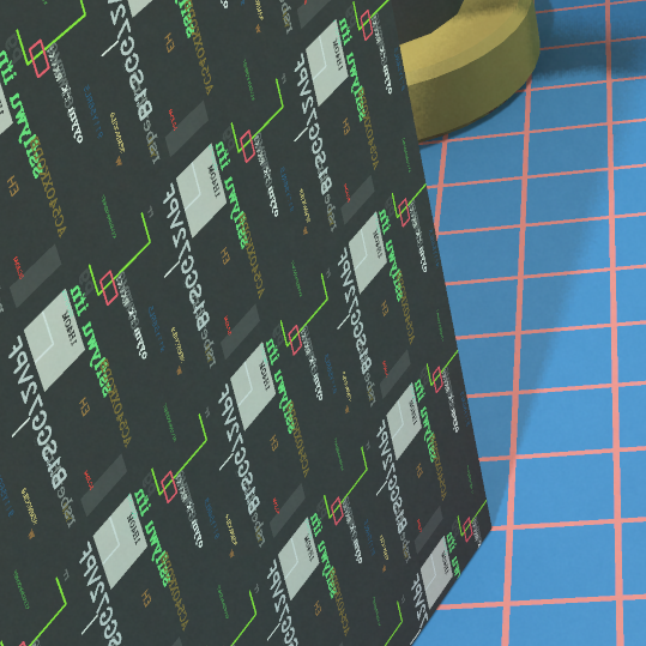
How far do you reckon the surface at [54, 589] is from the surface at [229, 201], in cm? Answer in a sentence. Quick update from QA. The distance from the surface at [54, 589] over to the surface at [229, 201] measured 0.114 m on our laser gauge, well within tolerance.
From the surface at [54, 589] to the surface at [229, 201] it is 11.4 centimetres.

